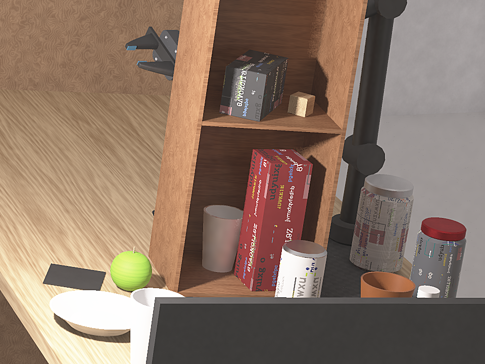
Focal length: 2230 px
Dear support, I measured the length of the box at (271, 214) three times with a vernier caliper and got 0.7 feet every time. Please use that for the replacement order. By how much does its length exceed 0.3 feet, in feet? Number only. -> 0.4
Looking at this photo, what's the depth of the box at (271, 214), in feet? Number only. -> 10.8
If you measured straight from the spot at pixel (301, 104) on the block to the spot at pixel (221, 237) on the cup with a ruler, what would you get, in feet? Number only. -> 0.8
